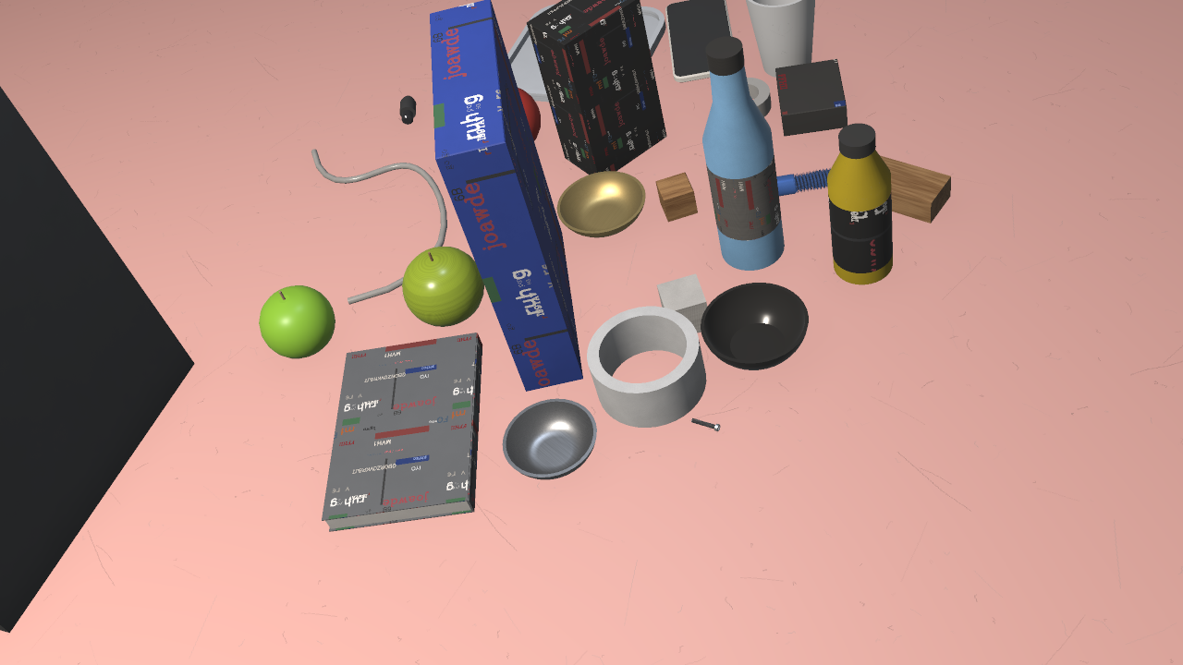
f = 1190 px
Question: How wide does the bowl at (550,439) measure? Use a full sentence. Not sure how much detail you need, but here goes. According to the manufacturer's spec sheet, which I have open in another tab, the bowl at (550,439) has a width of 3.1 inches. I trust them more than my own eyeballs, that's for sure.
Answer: In reality, the bowl at (550,439) is 3.1 inches wide.

